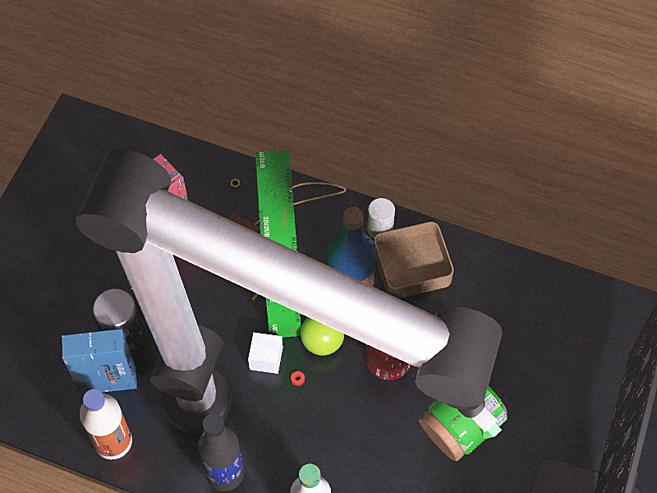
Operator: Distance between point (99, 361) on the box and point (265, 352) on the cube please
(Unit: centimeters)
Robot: about 27cm
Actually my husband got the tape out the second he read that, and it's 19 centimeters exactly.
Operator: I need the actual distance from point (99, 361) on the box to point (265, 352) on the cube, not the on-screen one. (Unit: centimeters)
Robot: 19cm
